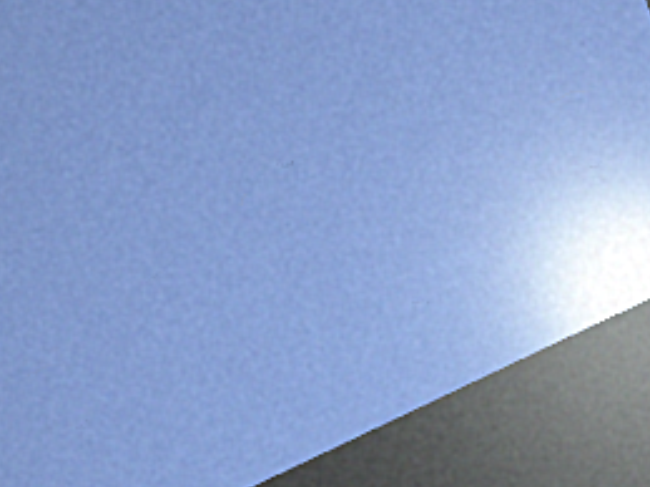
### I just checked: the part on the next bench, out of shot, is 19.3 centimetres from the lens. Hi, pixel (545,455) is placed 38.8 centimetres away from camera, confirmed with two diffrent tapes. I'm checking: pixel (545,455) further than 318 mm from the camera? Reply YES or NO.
YES.

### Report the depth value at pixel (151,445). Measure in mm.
That's 378 mm.

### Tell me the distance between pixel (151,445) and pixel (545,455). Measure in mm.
152 mm

